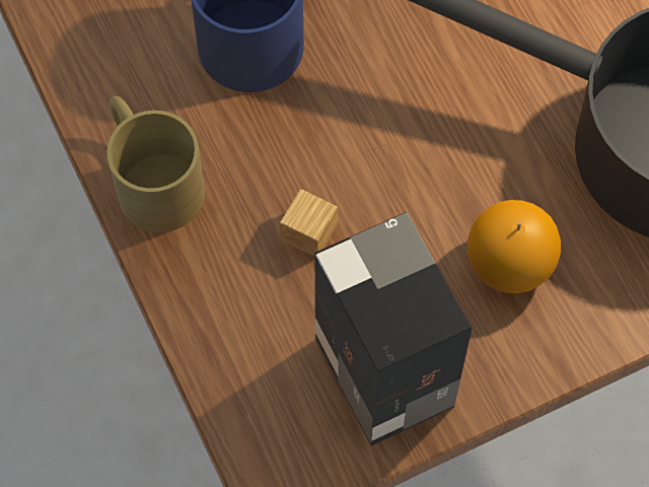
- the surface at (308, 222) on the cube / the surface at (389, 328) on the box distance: 203 mm.
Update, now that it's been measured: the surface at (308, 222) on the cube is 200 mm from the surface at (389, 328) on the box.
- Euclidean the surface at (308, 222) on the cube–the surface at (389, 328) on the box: 200 mm.
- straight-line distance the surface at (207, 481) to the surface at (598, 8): 942 mm.
